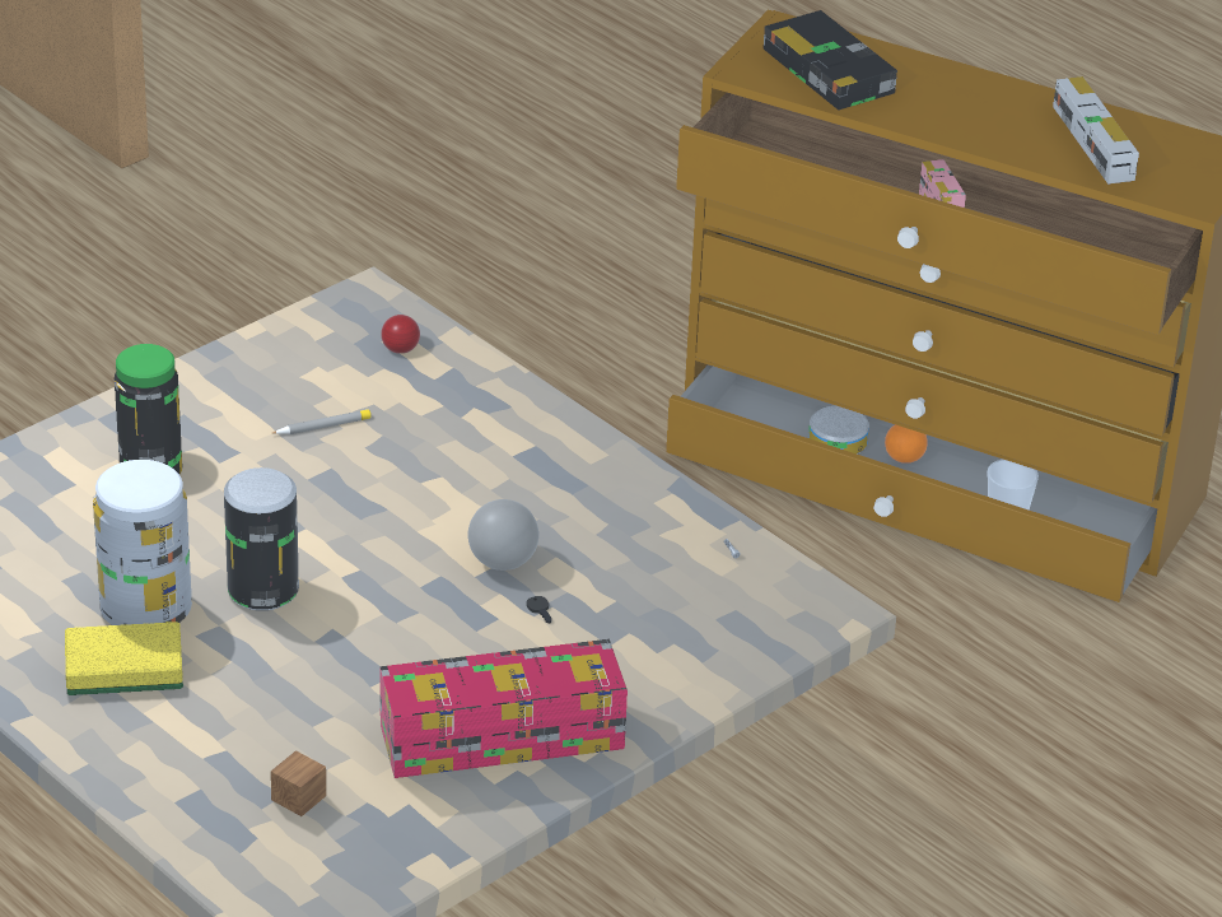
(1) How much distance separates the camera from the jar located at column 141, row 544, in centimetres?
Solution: 313 cm.
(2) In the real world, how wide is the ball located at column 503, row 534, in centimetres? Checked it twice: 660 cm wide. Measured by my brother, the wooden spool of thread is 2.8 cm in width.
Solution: I think there's been a mix-up: it looks like 6 cm, not 660 cm.
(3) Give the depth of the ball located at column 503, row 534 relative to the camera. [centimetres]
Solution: 325 cm.
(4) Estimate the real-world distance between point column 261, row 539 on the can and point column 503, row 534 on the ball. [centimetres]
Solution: 23 cm.
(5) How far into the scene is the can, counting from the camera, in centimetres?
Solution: 318 cm.
